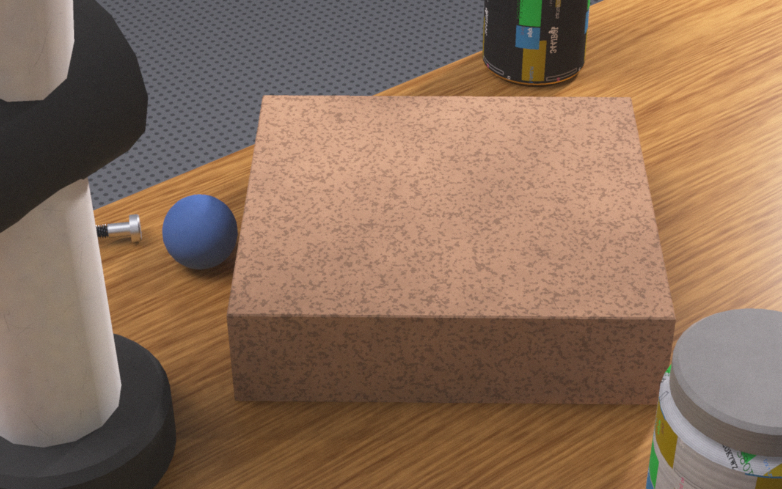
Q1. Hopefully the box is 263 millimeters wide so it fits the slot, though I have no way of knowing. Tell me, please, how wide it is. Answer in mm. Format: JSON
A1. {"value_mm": 205}

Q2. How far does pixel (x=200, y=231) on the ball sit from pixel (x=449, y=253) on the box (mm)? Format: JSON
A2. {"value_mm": 138}

